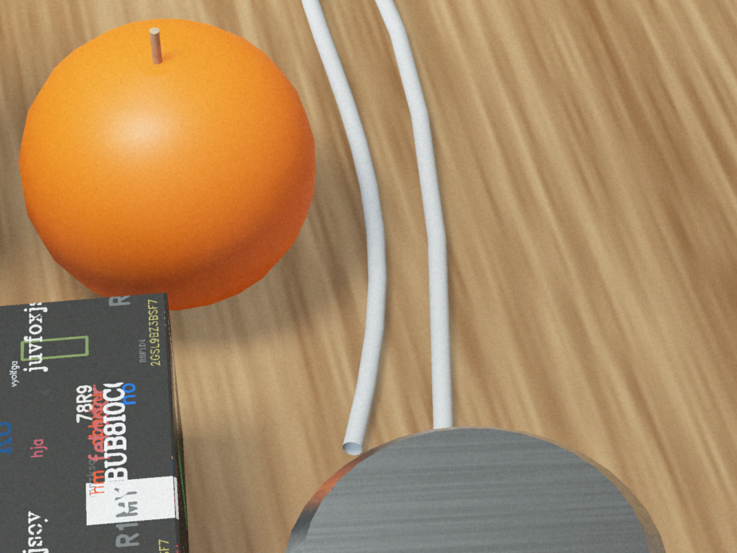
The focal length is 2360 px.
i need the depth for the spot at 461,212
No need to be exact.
26 inches
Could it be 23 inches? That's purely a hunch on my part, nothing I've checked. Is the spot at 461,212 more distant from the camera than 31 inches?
No
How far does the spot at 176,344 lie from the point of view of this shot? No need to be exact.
25 inches
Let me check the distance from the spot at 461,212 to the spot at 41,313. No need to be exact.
6 inches
